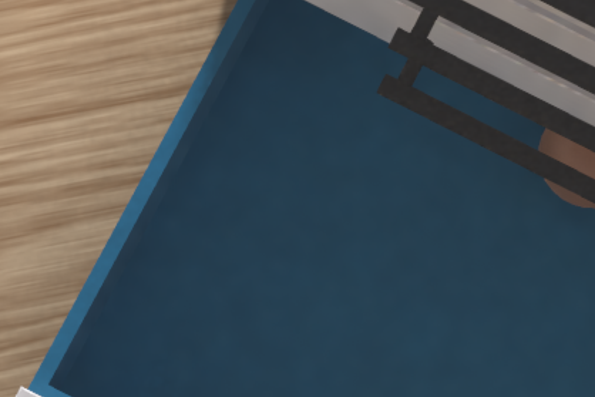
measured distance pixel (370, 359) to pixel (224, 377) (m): 0.08
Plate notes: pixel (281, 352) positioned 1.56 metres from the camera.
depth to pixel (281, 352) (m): 1.56
